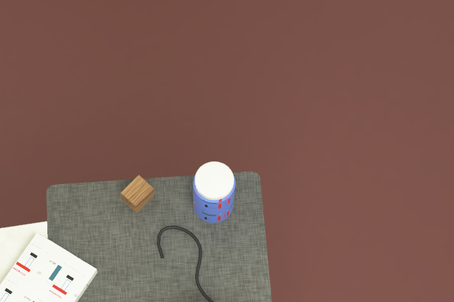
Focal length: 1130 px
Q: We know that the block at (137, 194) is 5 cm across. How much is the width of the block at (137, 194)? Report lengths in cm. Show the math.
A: Real size ≈ 5.0 cm (from the question)
So the width is 5.0 cm.
